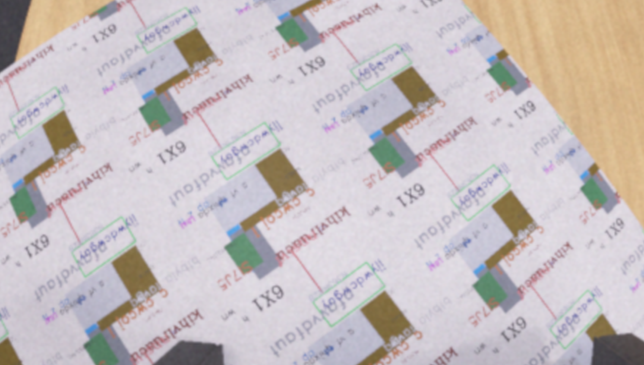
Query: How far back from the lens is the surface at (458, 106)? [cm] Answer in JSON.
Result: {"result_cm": 16.4}
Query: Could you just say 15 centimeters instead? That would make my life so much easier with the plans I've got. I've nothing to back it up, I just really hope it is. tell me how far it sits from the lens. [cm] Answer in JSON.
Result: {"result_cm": 16.4}
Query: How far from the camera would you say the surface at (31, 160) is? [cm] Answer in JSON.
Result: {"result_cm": 14.9}
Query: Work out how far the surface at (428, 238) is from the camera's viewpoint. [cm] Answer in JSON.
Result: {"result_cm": 15.1}
